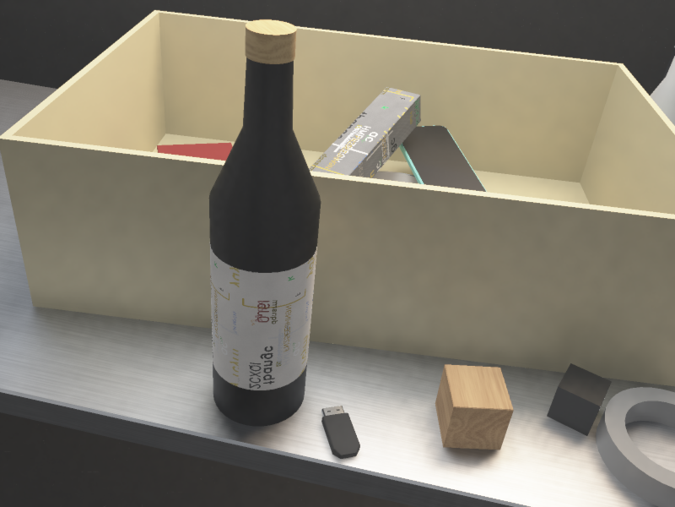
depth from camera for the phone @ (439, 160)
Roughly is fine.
0.83 metres.
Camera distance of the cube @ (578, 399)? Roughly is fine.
0.54 metres.
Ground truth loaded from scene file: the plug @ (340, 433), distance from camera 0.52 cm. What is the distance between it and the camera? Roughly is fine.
0.52 cm can't be right. It looks like about 0.52 metres.
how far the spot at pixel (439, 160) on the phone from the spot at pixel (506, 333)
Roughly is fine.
0.29 metres.
